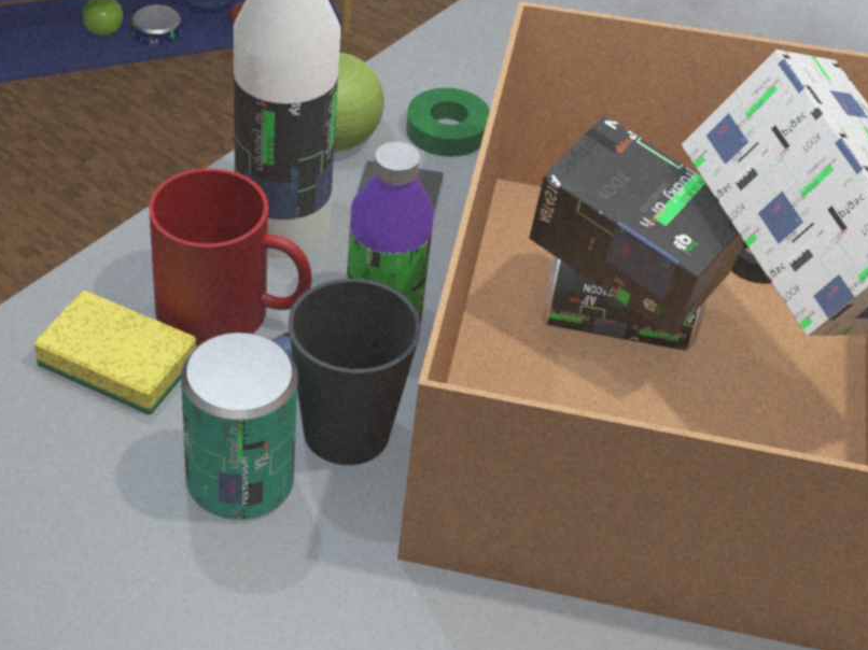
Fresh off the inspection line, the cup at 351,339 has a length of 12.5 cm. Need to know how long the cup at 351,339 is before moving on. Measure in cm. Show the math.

Actual size = 12.5 cm, as given
Answer: 12.5 cm
